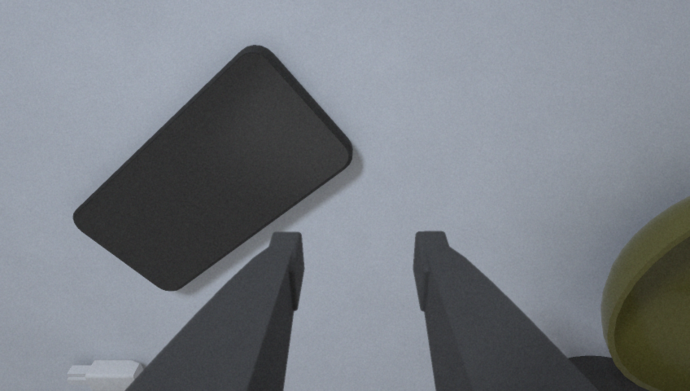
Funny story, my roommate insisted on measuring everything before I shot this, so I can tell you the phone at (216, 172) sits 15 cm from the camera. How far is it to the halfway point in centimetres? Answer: 7.5
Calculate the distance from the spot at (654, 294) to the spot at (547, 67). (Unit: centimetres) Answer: 11.4
